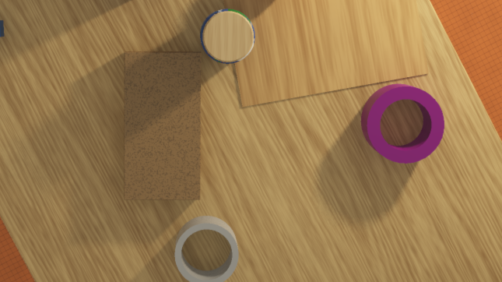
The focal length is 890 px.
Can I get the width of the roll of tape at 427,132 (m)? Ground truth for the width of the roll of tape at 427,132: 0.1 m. 0.1
